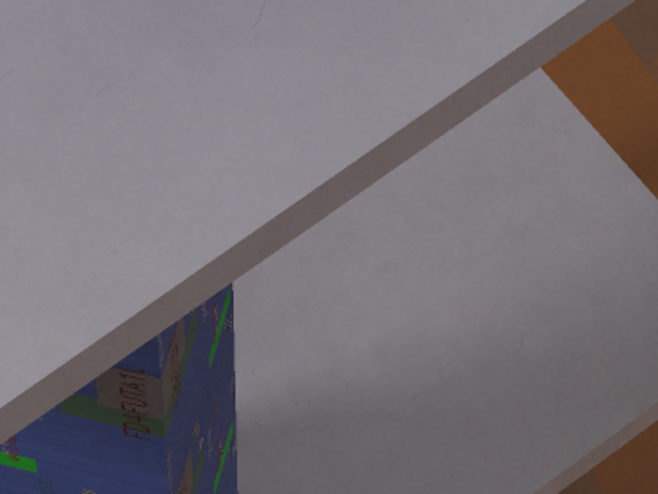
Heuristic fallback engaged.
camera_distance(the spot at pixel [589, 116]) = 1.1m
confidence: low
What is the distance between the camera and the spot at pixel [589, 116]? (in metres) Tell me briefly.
Somewhere near 1.109m.
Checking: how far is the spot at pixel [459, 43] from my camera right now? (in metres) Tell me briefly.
Its depth is about 0.57m.
